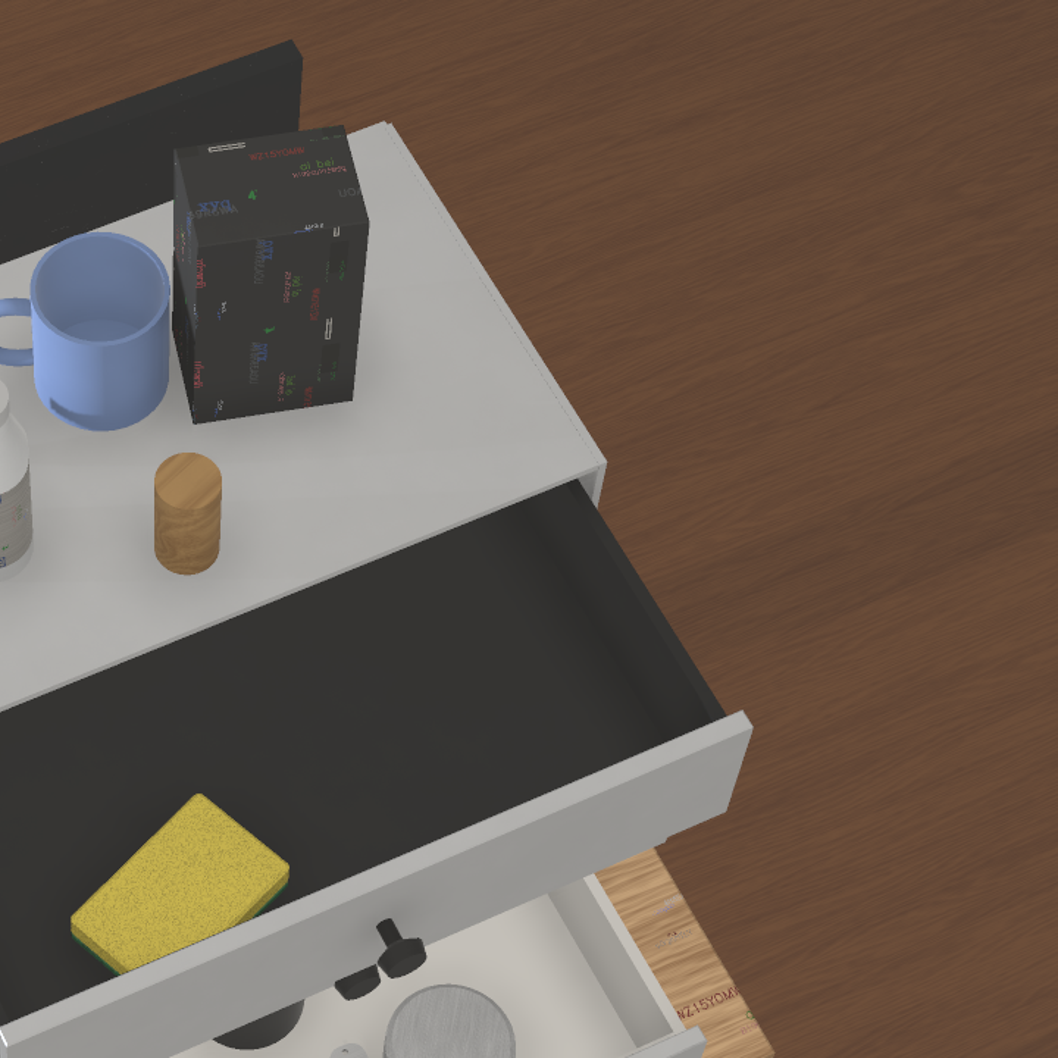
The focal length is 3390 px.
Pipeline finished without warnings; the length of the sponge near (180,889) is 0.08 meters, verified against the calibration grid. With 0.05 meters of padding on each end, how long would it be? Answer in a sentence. It works out to 0.18 meters.
